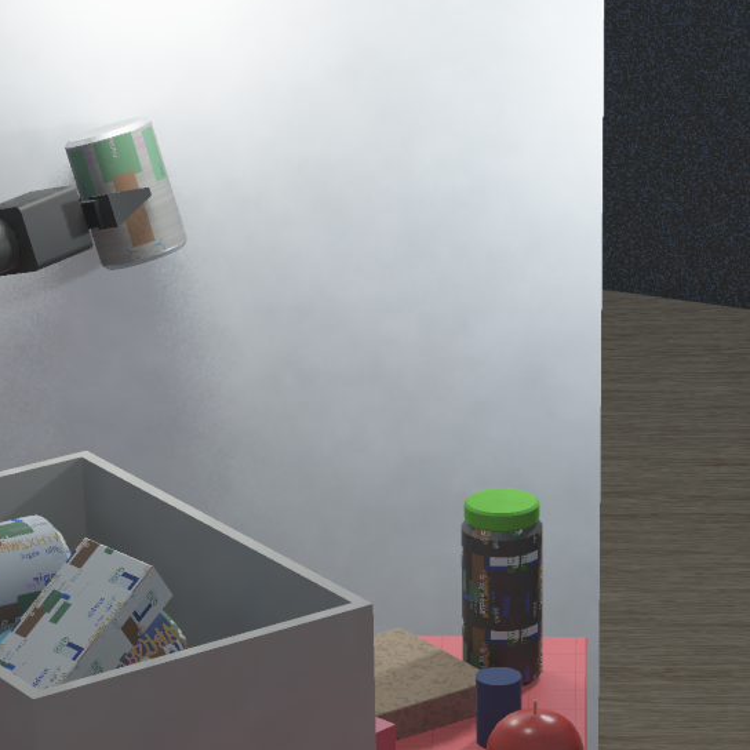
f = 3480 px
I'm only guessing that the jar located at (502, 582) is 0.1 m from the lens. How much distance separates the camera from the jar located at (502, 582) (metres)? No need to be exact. I'd estimate 2.6 m.
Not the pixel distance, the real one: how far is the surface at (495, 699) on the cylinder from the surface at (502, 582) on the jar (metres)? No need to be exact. It comes to 0.1 m.
